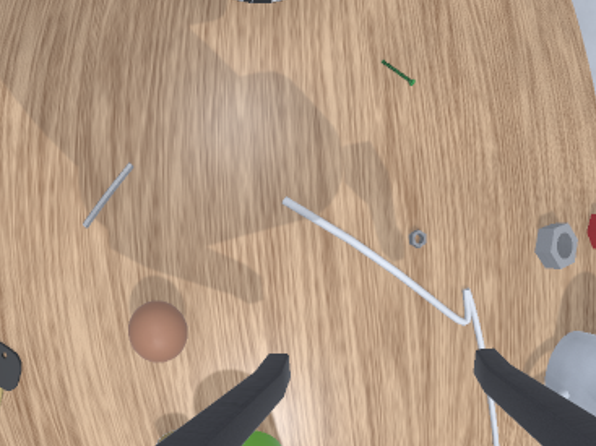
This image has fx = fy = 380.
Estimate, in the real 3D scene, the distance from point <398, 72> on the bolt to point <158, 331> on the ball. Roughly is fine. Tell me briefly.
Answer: Somewhere around 0.2 metres.
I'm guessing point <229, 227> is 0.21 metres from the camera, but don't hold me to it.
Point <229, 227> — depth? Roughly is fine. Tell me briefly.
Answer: I'd say 0.2 metres.
